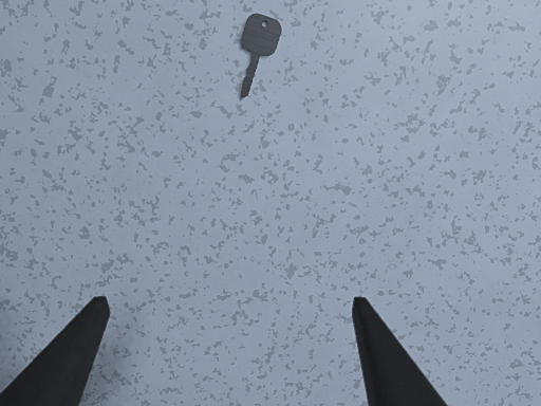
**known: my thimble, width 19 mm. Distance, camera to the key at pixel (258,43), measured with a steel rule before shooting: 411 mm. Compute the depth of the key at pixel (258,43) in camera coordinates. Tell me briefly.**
411 mm, going by the figure you gave.

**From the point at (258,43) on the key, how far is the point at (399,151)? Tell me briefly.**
162 mm

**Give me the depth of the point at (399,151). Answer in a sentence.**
That's 437 mm.

